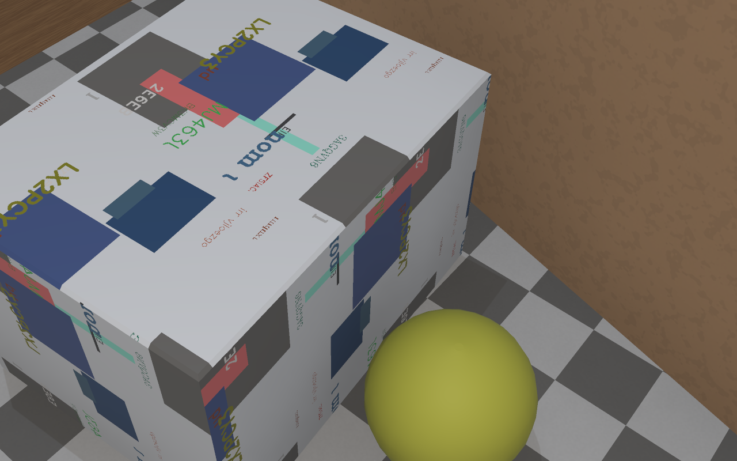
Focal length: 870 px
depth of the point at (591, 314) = 9.5 inches
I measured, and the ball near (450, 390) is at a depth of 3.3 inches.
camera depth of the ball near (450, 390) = 3.3 inches
